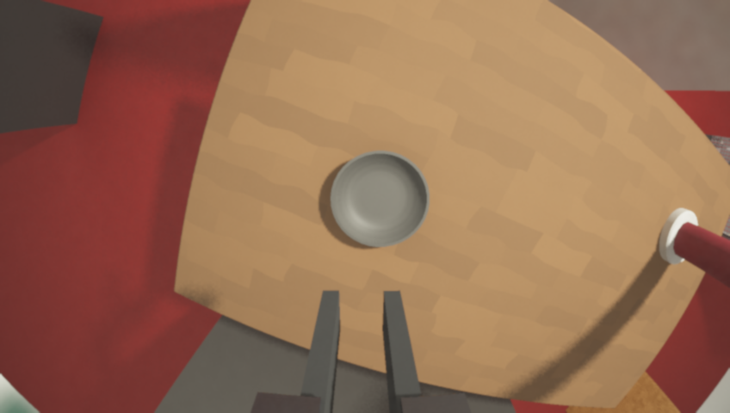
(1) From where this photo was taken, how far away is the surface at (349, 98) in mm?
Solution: 336 mm
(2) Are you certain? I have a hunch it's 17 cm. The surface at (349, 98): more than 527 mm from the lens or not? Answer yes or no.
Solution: no
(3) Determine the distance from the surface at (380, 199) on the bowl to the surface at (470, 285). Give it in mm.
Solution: 159 mm
